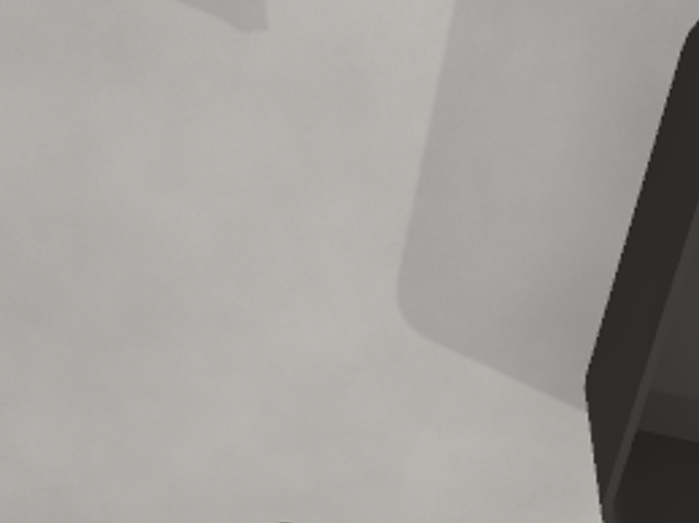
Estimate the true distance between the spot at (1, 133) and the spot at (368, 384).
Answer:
4.9 inches
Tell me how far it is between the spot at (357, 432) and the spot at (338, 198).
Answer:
3 inches
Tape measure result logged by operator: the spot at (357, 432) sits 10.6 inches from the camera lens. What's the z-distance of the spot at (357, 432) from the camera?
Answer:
10.6 inches
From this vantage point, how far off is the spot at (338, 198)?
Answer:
9.7 inches
